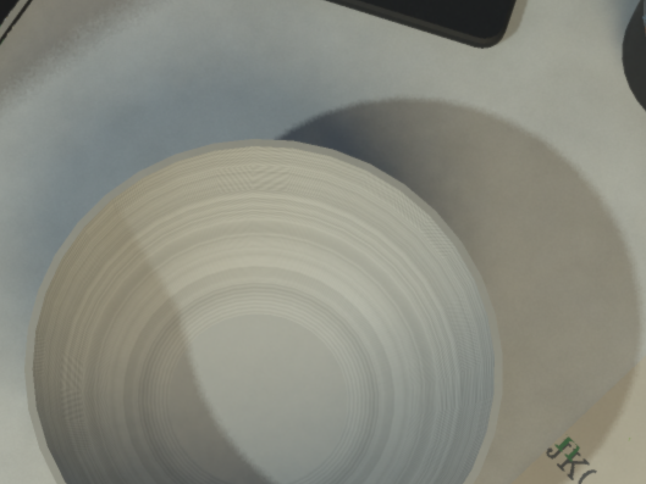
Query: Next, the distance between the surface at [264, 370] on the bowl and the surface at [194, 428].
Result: approx. 36 millimetres
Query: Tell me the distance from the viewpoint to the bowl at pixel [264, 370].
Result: approx. 754 millimetres
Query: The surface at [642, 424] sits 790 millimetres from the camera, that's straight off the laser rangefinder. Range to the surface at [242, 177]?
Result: approx. 764 millimetres
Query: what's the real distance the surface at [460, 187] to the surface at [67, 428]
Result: approx. 202 millimetres
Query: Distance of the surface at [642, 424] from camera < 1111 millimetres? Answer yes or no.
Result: yes
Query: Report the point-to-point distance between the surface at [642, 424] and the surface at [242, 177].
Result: approx. 194 millimetres
